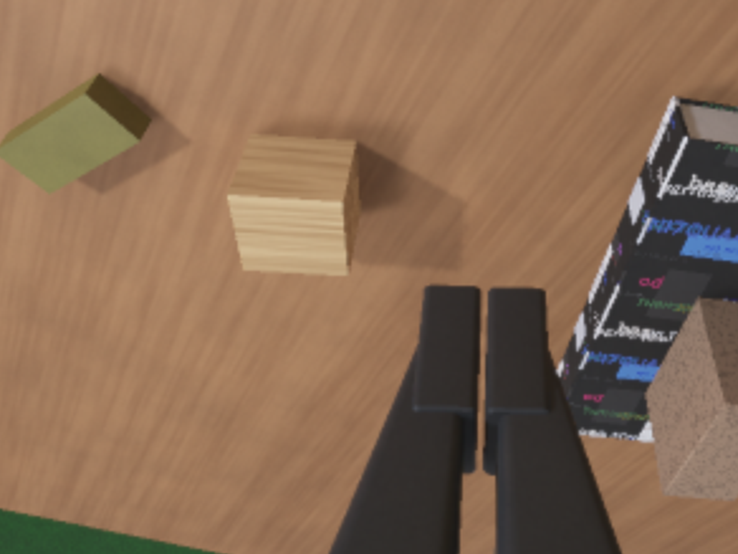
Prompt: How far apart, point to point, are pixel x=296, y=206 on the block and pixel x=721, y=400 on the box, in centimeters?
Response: 17.8 centimeters

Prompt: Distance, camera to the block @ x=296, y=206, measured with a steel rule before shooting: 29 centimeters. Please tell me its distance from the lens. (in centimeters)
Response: 29 centimeters

